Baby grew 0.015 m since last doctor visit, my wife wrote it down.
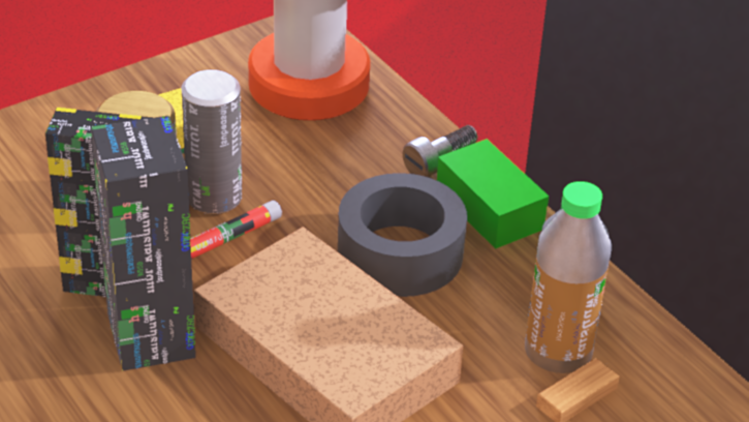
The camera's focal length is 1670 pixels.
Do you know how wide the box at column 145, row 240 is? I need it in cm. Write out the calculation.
Distance ≈ 135.0 cm
Edge pixels: (101, 247), (189, 239)
Span in the image = √((189 - 101)² + (247 - 239)²) = 88 px
Actual span = distance × span in the image / focal length = 135.0 × 88 / 1670 = 7.1 cm
